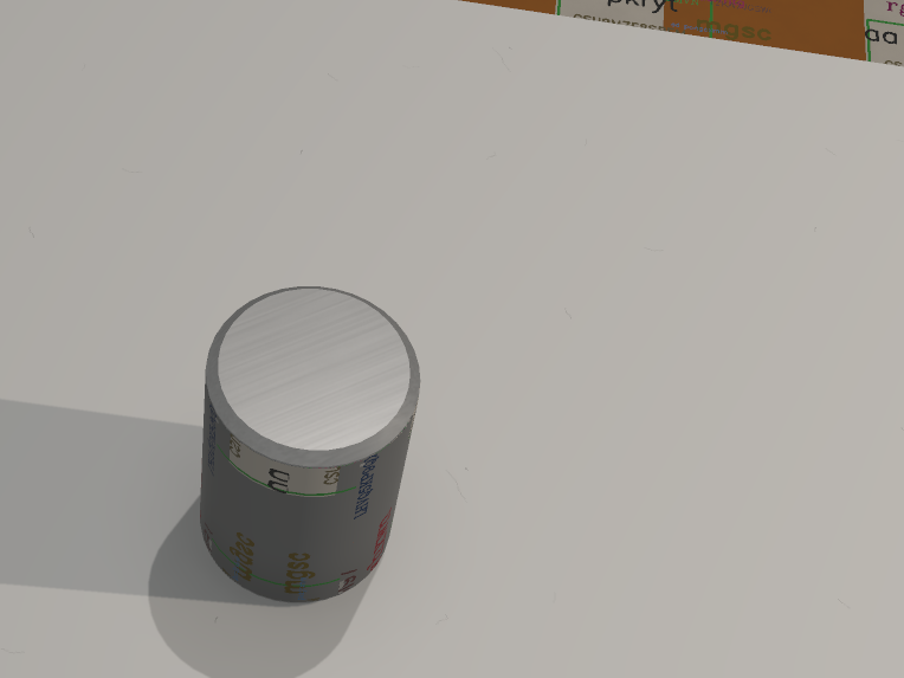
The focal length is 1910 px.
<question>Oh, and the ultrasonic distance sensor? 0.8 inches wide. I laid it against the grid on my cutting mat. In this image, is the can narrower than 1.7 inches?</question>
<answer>no</answer>
